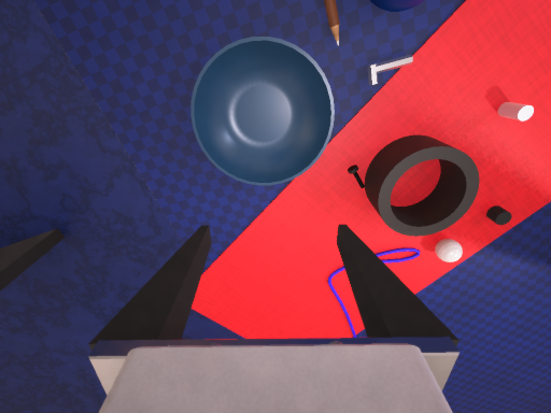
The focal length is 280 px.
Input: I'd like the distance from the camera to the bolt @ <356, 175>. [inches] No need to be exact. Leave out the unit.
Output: 12
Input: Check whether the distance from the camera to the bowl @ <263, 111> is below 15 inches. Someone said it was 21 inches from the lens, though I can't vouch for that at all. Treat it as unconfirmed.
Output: yes
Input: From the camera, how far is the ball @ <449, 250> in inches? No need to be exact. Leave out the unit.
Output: 14
